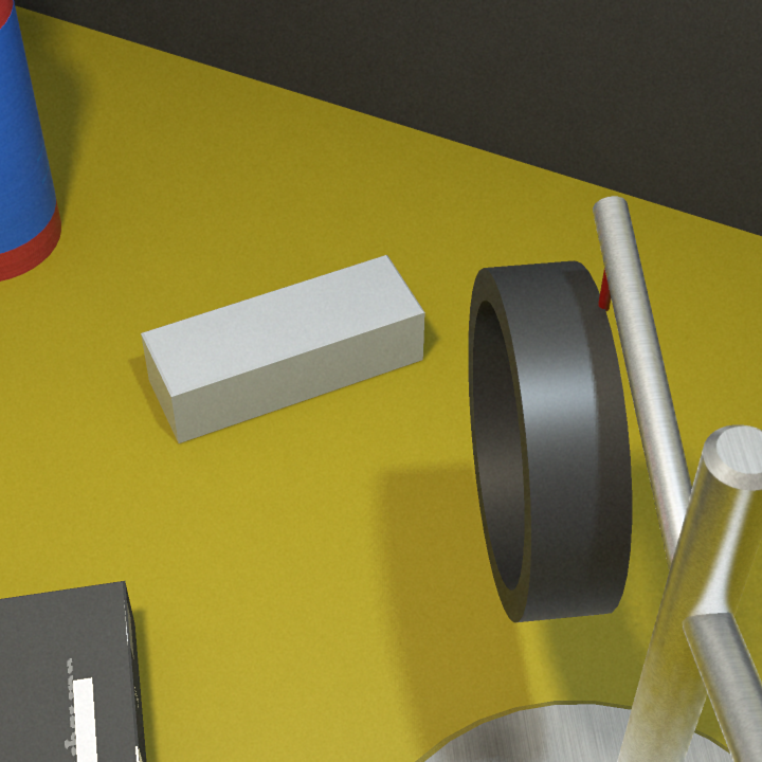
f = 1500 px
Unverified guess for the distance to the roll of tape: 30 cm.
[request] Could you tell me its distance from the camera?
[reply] around 34.6 cm
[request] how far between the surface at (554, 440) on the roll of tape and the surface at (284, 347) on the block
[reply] around 21.5 cm
